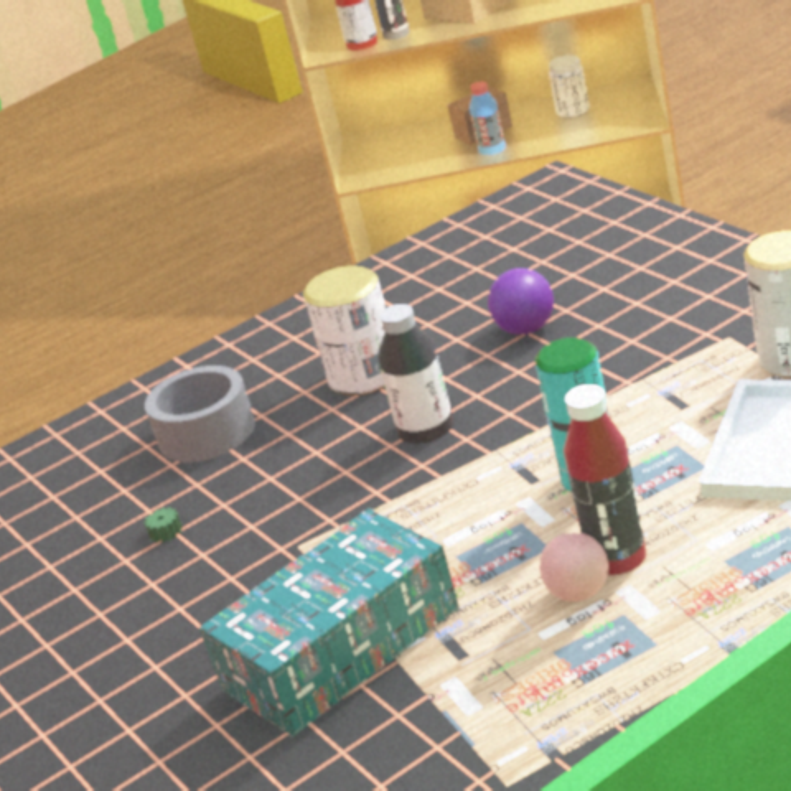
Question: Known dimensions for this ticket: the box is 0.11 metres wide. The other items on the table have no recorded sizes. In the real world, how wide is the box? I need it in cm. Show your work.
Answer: Physical span = 11.0 cm (as stated)
Answer: 11.0 cm
